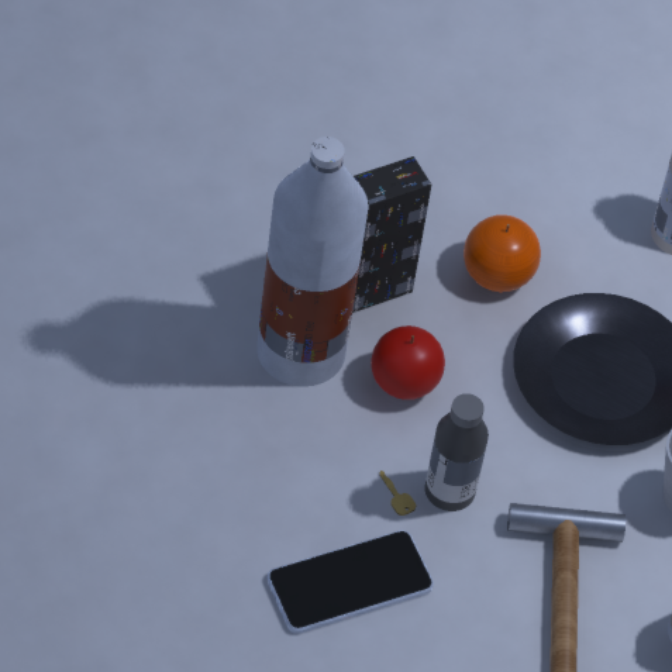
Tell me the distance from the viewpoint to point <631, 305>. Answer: About 2.99 metres from the camera.
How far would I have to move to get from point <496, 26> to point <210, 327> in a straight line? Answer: The distance is about 0.52 metres.
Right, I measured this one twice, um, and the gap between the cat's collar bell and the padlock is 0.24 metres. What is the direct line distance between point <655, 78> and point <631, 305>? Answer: They're about 0.32 metres apart.
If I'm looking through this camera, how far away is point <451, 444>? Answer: Its depth is about 2.77 metres.
